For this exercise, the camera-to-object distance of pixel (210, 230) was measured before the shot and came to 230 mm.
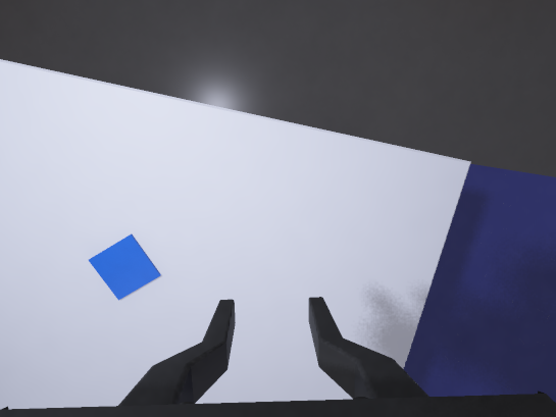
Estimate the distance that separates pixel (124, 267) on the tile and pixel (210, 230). 66 mm
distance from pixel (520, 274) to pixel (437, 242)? 221 mm
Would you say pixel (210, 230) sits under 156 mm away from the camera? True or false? false
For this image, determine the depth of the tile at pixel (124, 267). 231 mm
